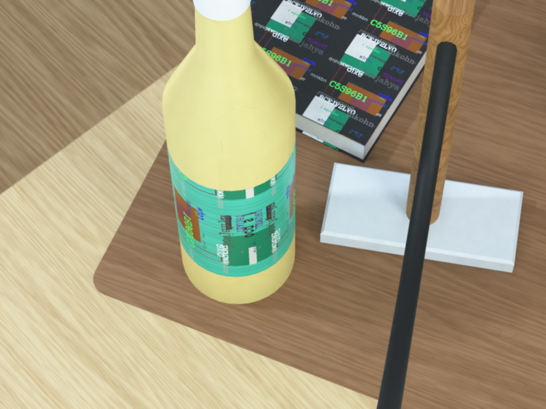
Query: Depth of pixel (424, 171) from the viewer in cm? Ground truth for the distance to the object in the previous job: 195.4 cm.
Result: 88.8 cm
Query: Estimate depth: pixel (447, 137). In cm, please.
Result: 94.9 cm
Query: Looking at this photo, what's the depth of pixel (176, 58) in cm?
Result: 200.9 cm
